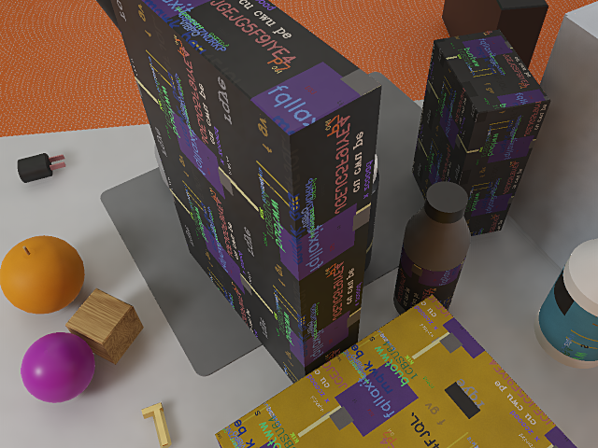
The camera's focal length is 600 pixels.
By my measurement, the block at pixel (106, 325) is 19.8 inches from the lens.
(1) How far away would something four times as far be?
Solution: 79.2 inches
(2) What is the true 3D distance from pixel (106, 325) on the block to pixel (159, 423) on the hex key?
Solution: 3.7 inches
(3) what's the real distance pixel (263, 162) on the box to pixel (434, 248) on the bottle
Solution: 7.9 inches
